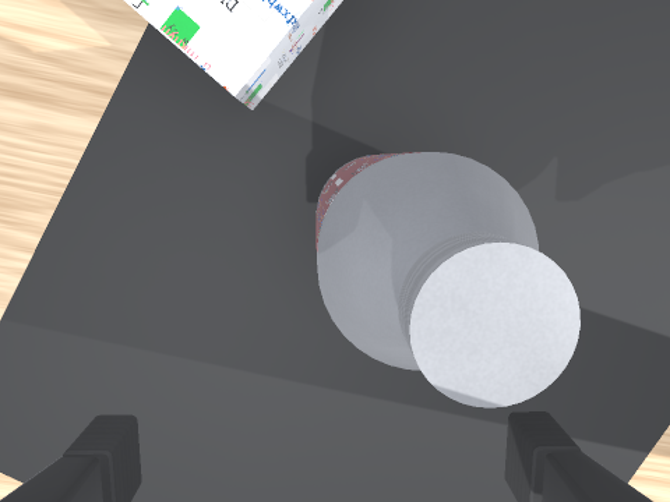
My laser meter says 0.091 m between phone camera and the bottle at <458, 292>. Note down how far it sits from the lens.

0.091 m, as you mentioned.

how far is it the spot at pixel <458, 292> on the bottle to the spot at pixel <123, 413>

Straight line: 0.246 m.

